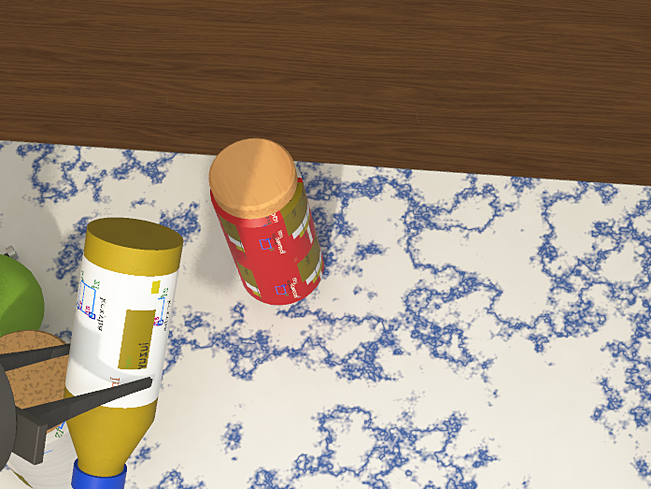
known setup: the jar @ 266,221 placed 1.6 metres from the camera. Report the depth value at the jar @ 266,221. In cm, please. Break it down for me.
Distance from the camera ~ 160.0 cm (given)
Answer: 160.0 cm
